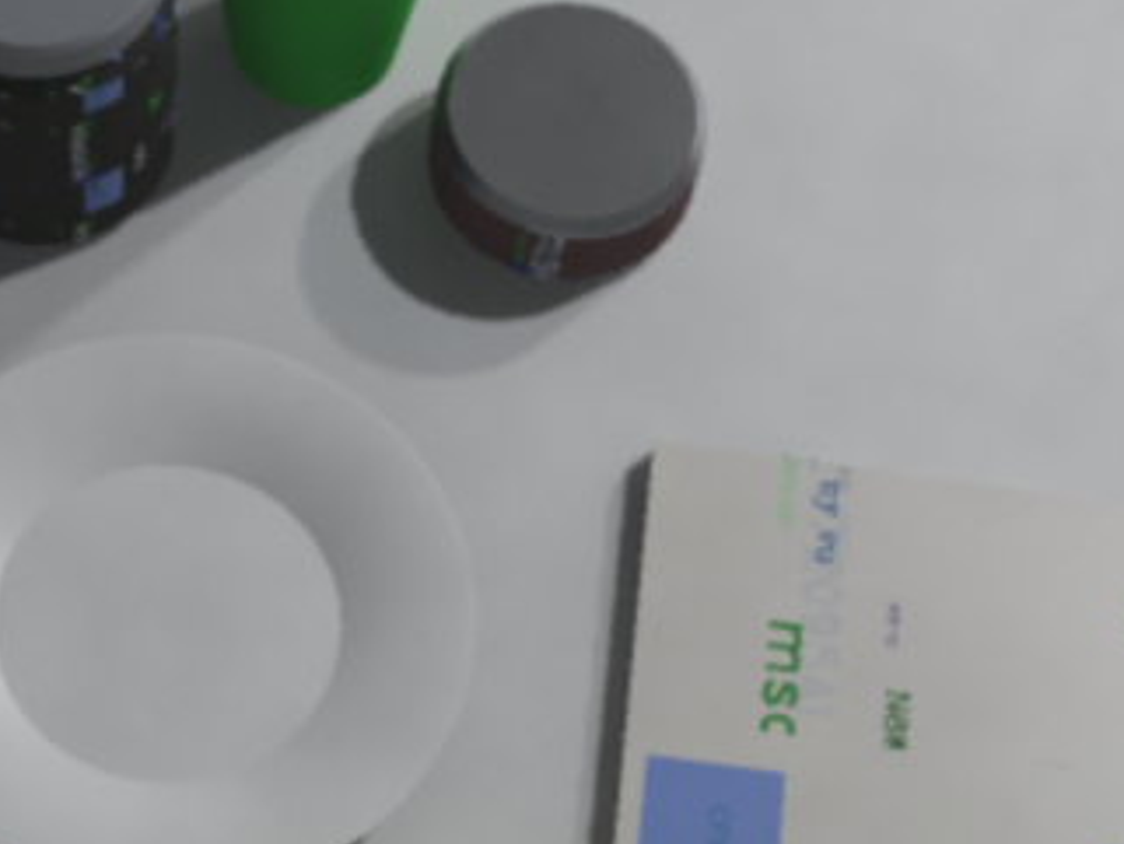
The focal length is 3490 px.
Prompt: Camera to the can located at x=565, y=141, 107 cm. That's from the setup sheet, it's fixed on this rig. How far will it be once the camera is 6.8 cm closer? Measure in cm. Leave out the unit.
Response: 100.2

